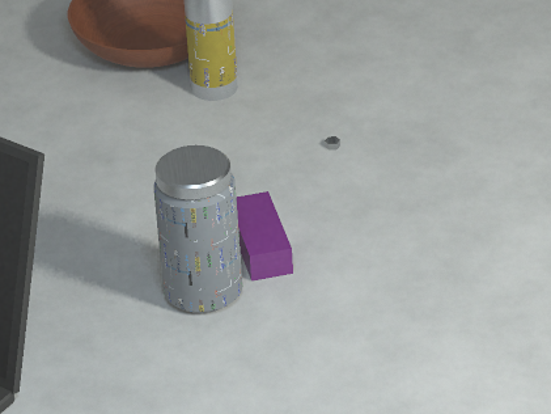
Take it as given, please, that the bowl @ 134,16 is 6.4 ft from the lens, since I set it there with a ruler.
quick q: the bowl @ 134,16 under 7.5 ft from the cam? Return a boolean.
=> True
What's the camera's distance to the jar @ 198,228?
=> 5.3 ft.
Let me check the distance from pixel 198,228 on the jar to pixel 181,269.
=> 0.1 ft.
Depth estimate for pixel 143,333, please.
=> 5.4 ft.
